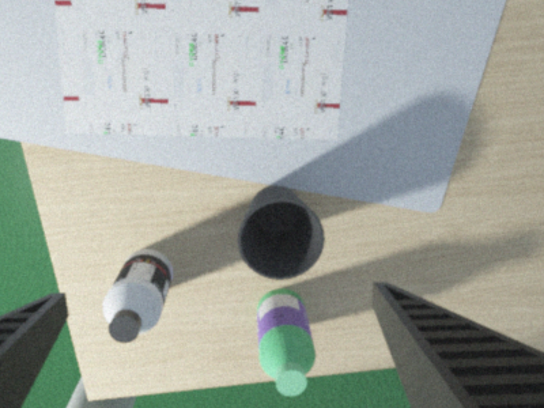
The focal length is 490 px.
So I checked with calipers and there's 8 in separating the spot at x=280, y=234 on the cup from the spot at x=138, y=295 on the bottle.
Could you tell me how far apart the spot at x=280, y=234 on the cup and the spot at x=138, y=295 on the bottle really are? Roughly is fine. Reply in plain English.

Straight-line distance, the spot at x=280, y=234 on the cup to the spot at x=138, y=295 on the bottle: 8 in.

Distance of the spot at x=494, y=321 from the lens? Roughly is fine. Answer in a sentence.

Relative to the camera, the spot at x=494, y=321 sits at a depth of 29 in.

